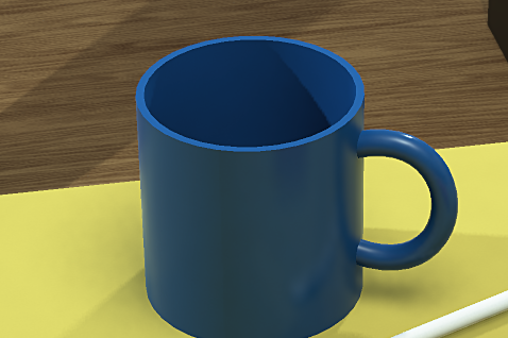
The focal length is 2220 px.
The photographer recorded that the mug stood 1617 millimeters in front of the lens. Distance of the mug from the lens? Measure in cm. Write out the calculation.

Distance from the camera = 161.7 cm (your figure)
So the depth is 161.7 cm.
